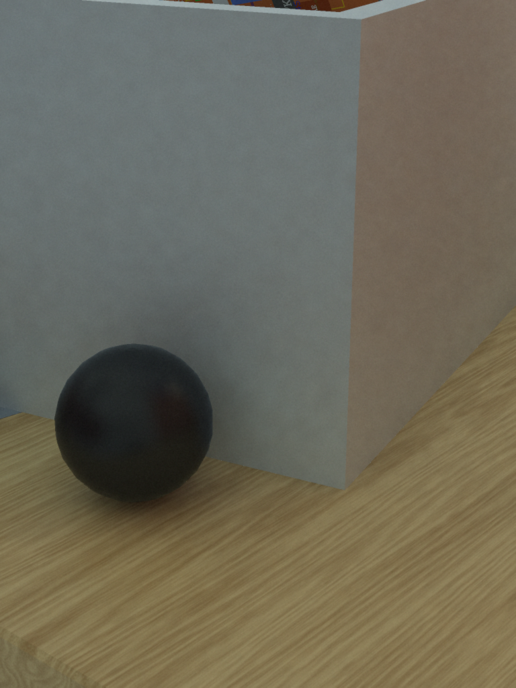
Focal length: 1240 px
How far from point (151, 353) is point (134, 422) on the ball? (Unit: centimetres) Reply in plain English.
They're about 2.9 cm apart.
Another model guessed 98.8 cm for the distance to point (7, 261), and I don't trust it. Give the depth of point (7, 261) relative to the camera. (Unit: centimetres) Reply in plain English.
Roughly 49.7 cm.
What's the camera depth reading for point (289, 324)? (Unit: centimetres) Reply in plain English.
44.6 cm.
